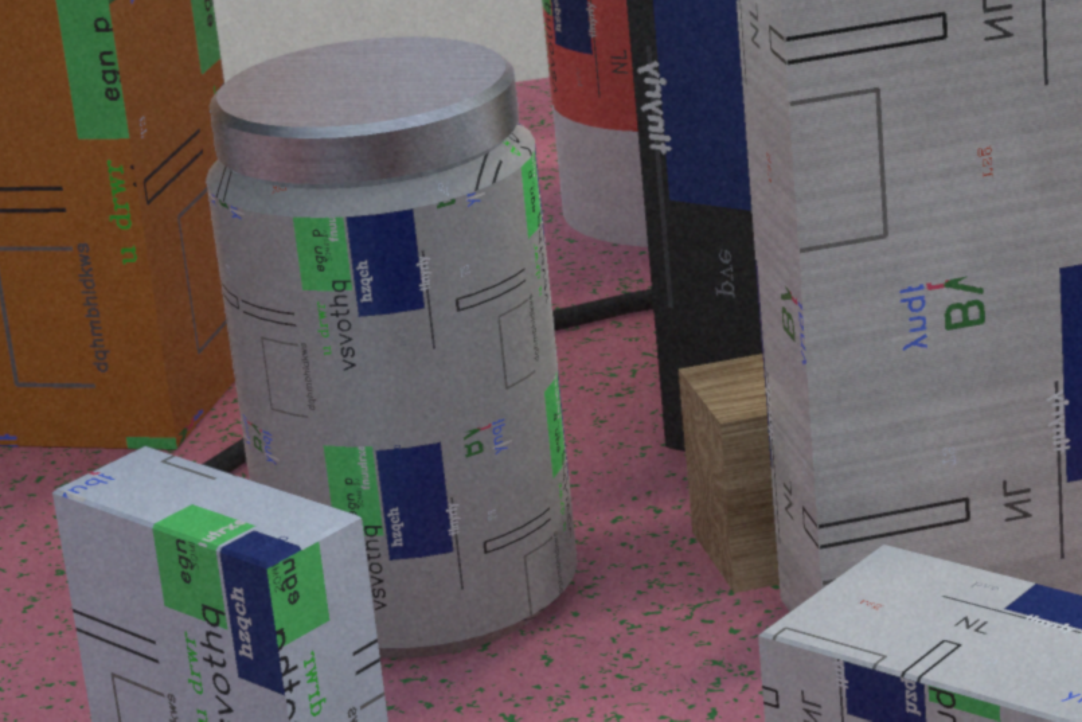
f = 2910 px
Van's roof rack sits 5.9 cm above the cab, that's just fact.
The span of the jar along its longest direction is 15 cm.
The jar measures 8 cm across.
